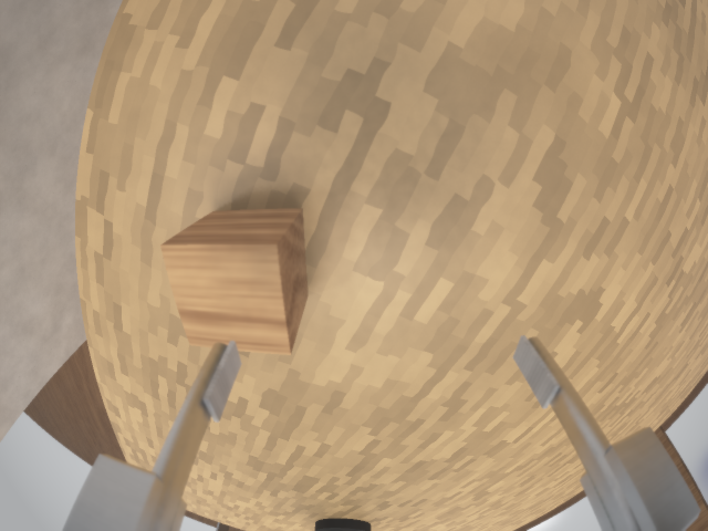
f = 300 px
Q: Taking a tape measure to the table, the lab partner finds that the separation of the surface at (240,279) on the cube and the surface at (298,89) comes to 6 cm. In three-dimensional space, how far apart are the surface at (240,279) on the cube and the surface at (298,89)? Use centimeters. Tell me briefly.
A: Straight line: 6 cm.
